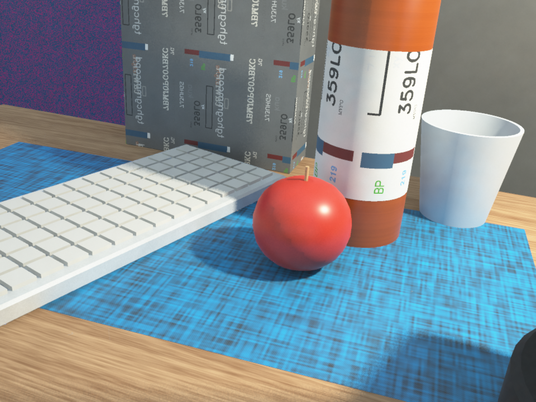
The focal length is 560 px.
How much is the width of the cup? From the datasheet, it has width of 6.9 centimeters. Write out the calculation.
Actual size = 6.9 cm (your figure)
Answer: 6.9 cm
